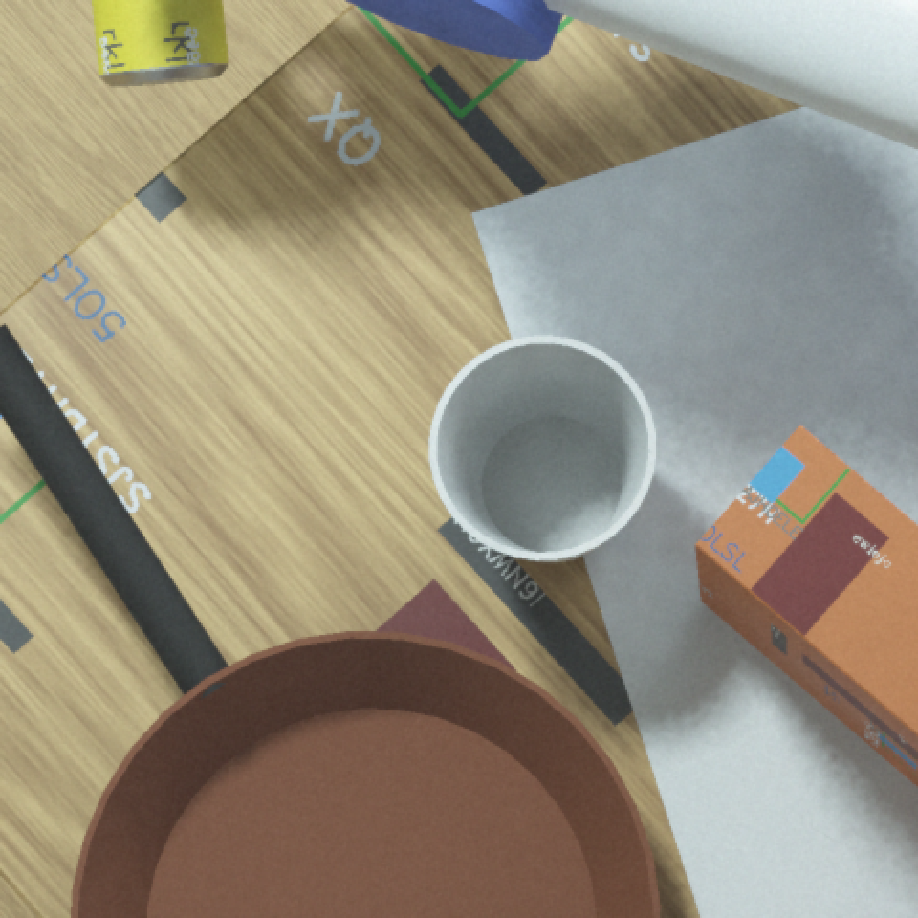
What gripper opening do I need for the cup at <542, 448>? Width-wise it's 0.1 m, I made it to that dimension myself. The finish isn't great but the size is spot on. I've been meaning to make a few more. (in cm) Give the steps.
True size = 10.0 cm (your figure)
Answer: 10.0 cm
